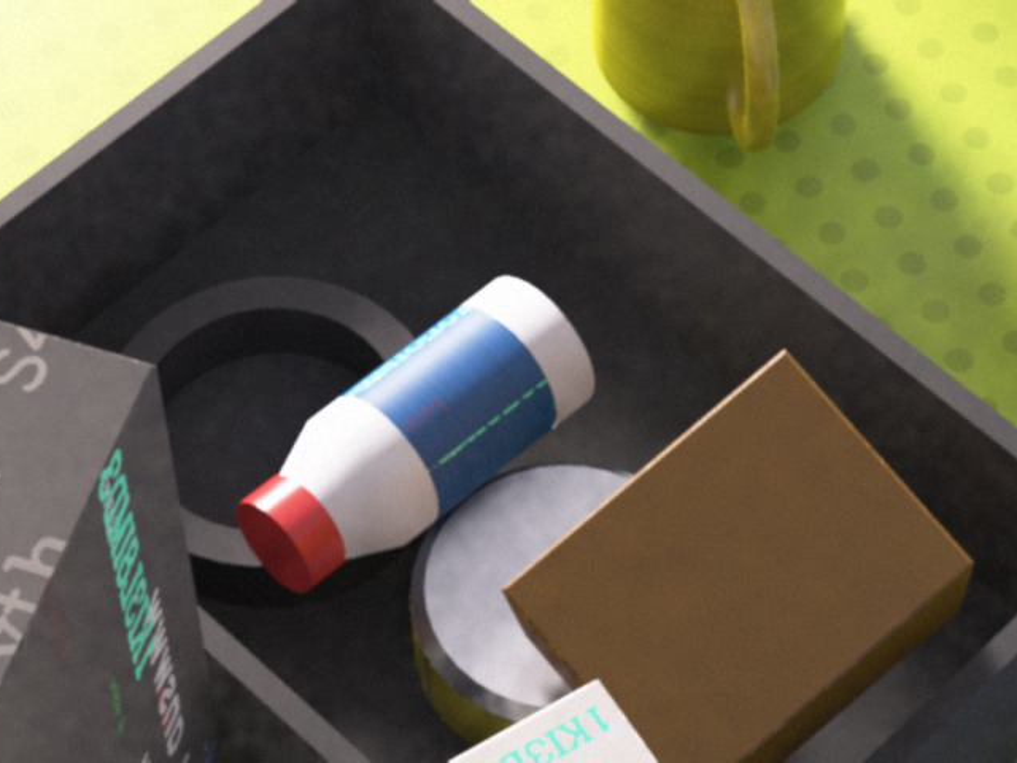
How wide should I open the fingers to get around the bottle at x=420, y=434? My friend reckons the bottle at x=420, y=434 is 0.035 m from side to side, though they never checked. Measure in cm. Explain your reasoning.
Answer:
Distance ~ 103.1 cm
Edges: (366, 379), (459, 501)
Span in pixels = sqrt((459 - 366)**2 + (501 - 379)**2) = 153 px
Focal length ~ 3750 px
Real span = distance * span in pixels / focal length = 103.1 * 153 / 3750 = 4.2 cm
